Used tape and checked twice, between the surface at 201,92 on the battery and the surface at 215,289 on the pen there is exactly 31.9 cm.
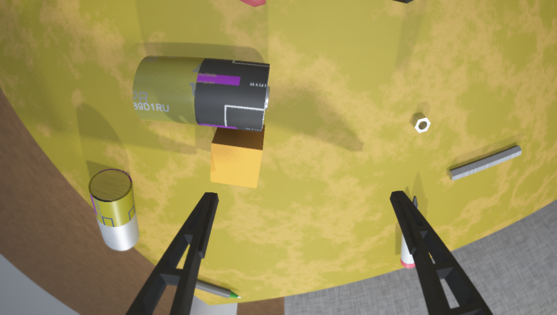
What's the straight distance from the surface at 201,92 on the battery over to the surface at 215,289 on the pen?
It comes to 31.9 cm.

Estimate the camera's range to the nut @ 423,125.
20.5 cm from the camera.

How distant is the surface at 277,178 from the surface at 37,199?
291 cm

